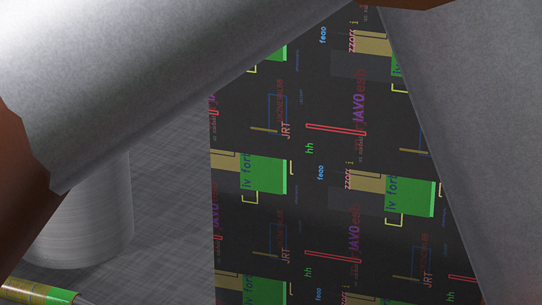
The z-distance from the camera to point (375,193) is 27.1 in.
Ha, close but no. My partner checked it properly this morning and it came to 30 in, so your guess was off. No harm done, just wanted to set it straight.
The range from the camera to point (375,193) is 30 in.
